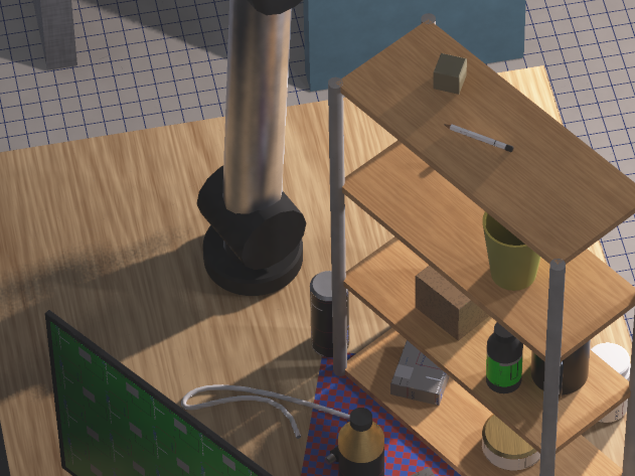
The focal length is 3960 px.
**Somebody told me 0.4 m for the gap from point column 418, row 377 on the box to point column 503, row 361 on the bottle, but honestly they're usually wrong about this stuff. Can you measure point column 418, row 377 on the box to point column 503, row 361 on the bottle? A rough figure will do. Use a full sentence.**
The Euclidean distance from point column 418, row 377 on the box to point column 503, row 361 on the bottle measures 0.3 m.

